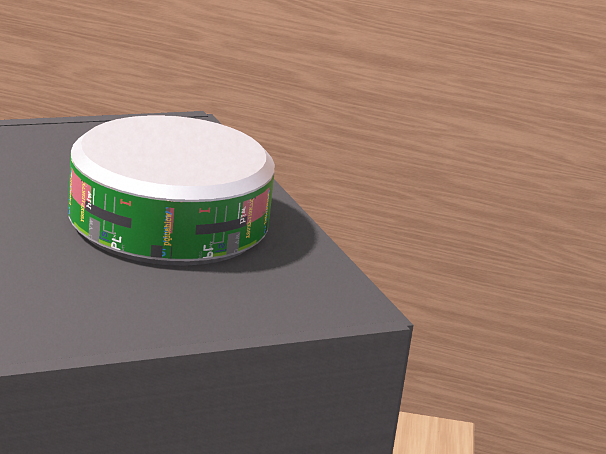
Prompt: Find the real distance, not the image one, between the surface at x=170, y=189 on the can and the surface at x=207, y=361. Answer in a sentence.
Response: The distance is about 0.079 meters.

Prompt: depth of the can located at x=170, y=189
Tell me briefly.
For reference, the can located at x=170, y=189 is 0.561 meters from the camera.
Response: 0.561 meters from the camera.

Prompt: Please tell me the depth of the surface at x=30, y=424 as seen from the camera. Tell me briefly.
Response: 0.499 meters from the camera.

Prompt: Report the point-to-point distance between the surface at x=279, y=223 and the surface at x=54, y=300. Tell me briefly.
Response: 0.123 meters

